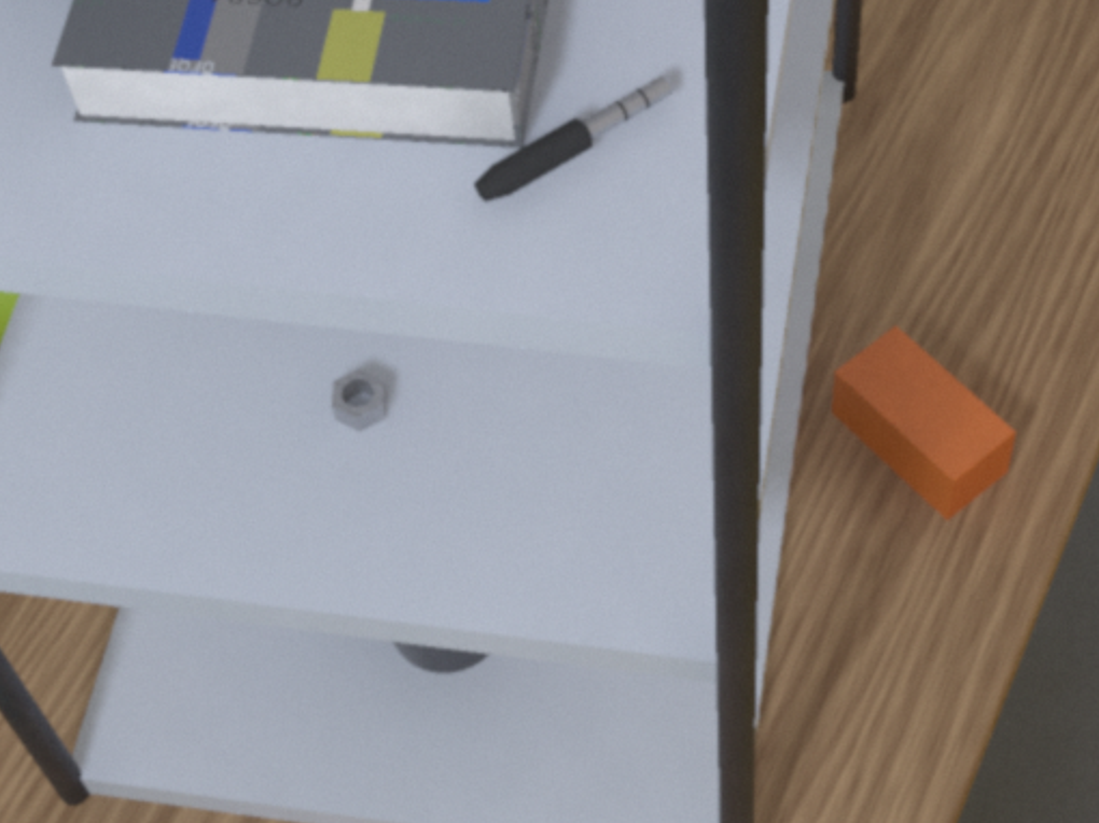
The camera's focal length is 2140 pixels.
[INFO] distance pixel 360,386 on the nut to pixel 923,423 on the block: 31.4 centimeters.
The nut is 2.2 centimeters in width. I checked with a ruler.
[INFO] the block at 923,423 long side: 9.7 centimeters.
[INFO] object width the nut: 2.2 centimeters.
